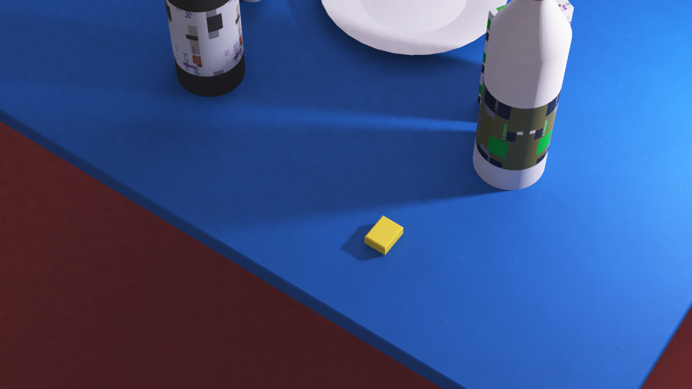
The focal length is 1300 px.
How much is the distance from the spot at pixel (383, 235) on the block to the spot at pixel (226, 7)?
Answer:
approx. 0.33 meters
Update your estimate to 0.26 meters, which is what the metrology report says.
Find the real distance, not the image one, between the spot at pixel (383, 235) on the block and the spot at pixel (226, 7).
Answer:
0.26 meters
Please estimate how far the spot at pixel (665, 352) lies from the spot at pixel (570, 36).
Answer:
approx. 0.96 meters
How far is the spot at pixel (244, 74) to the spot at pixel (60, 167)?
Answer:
approx. 0.9 meters
